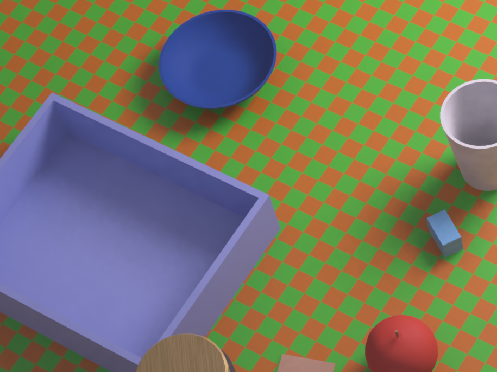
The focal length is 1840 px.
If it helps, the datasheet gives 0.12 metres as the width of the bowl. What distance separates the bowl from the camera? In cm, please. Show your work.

True size = 12.0 cm, as given
Endpoints: (159, 59), (275, 59)
Size in pixels = 275 − 159 = 116 px
Depth = focal length × true size / size in pixels = 1840 × 12.0 / 116 = 190.3 cm
